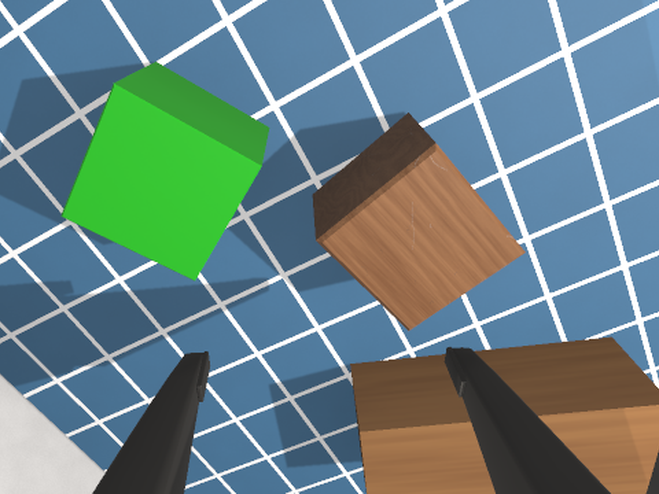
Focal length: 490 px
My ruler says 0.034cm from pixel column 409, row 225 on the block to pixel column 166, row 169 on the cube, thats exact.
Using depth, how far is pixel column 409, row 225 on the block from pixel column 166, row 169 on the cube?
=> I think there's been a mix-up: it looks like 7.7cm, not 0.034cm.
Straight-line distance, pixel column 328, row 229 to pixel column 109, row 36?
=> approx. 10.3cm
